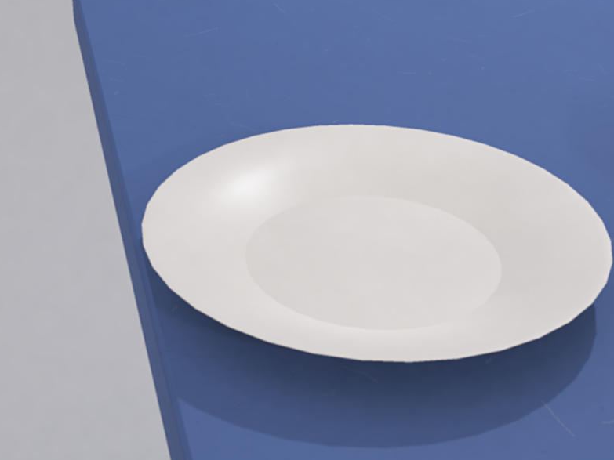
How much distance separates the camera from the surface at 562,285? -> 14 inches.
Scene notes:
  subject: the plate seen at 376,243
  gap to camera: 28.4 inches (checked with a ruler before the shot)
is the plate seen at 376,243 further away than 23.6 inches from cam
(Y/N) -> Y.
